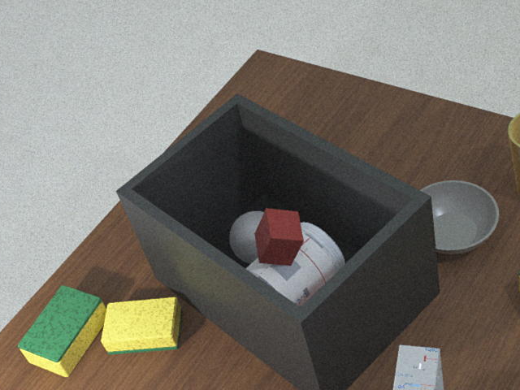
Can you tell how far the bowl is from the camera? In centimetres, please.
113.4
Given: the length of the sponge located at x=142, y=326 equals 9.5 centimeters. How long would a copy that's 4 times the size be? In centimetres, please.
38
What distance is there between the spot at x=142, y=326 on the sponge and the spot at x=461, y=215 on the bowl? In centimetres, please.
41.9
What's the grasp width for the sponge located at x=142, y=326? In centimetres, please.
6.4
